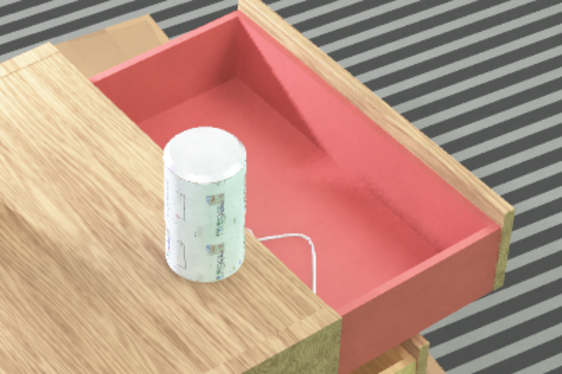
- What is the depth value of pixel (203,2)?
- Approximately 12.5 ft.
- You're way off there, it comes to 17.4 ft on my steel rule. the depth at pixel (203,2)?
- 17.4 ft.
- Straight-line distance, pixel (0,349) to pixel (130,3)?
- Approximately 10.6 ft.
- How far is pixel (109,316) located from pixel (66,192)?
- Approximately 0.7 ft.
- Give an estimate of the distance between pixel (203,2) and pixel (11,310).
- Approximately 10.5 ft.
